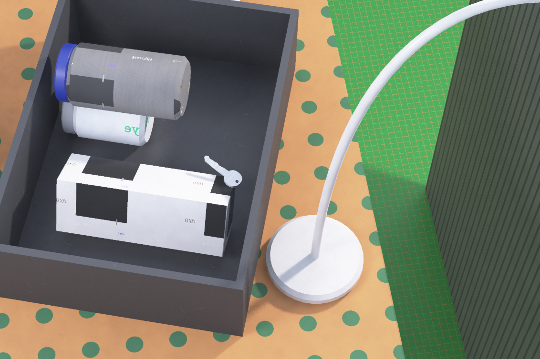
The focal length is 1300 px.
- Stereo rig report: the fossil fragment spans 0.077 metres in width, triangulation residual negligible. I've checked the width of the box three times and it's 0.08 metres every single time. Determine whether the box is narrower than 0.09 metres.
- Yes.
